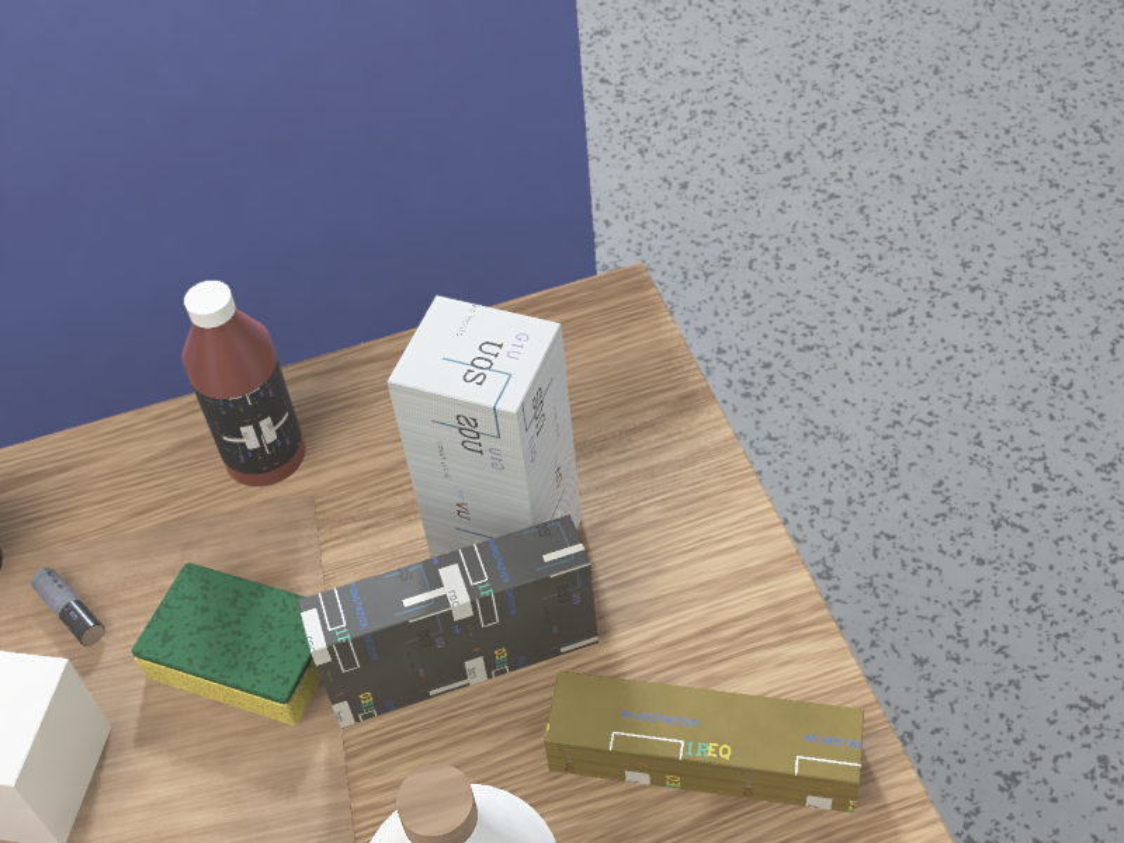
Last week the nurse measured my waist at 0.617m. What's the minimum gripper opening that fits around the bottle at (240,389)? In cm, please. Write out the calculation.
Distance ≈ 100.7 cm
Opposite edges: (197, 396), (280, 369)
Apparent size = √((280 - 197)² + (396 - 369)²) = 87 px
Focal length ≈ 1490 px
Physical size = distance · apparent size / focal length = 100.7 · 87 / 1490 = 5.9 cm
